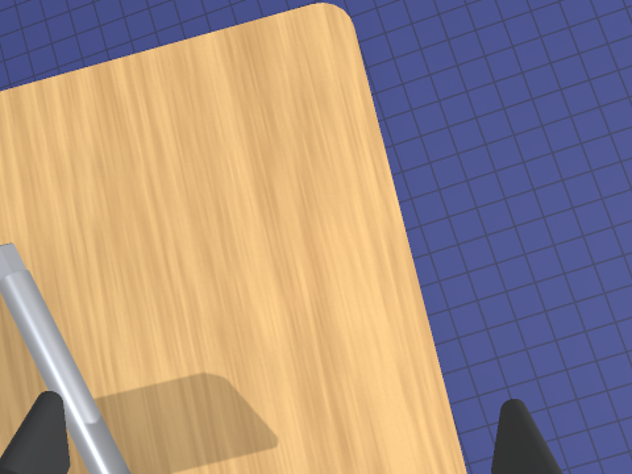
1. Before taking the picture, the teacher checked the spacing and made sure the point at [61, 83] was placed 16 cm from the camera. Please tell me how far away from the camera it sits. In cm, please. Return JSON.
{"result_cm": 16}
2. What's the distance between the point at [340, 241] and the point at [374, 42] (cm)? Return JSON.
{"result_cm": 4.6}
